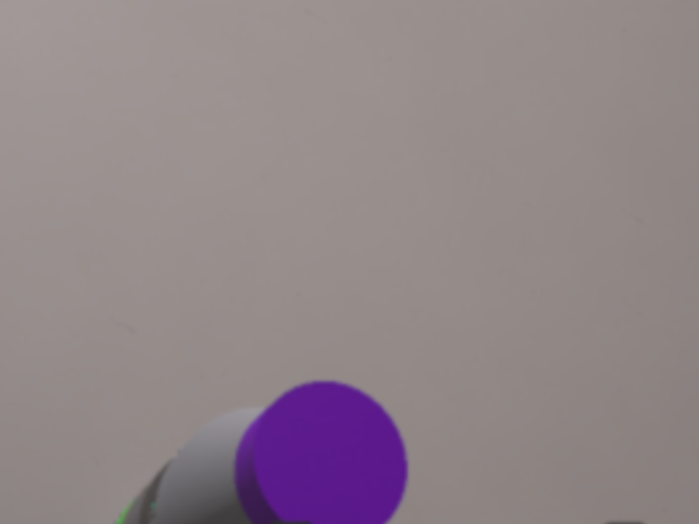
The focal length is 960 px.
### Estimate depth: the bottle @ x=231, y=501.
It's 181 mm away.

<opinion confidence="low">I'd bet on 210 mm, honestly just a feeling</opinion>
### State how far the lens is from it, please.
About 181 mm from the camera.

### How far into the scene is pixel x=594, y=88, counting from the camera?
Somewhere near 441 mm.

